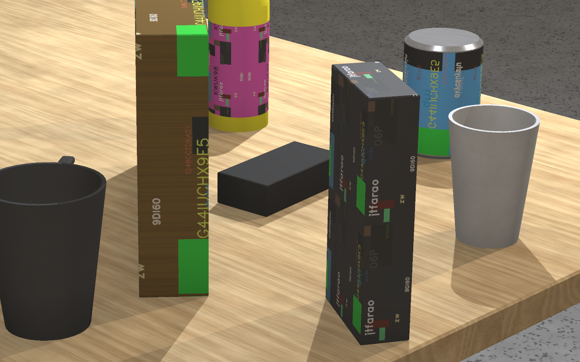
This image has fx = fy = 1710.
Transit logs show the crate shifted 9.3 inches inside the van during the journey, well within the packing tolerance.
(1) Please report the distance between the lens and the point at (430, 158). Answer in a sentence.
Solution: The distance from the camera to the point at (430, 158) is 63.3 inches.
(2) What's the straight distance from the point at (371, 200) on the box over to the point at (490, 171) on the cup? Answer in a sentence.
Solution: A string stretched from the point at (371, 200) on the box to the point at (490, 171) on the cup would measure 8.3 inches.
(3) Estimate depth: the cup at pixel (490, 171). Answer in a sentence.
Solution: Measured from the camera, the cup at pixel (490, 171) is 54 inches away.
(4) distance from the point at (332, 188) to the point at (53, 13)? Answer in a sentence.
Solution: A string stretched from the point at (332, 188) to the point at (53, 13) would measure 36 inches.
